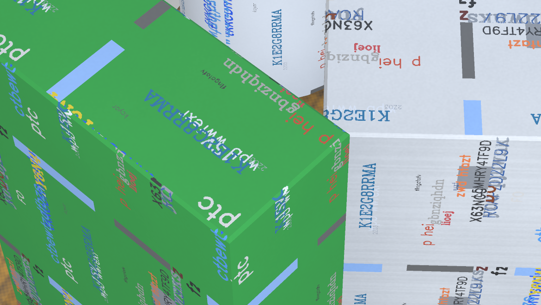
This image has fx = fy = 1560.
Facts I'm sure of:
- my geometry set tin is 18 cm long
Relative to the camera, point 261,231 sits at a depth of 33 cm.
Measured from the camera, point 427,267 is 43 cm away.
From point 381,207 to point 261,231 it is 9 cm.
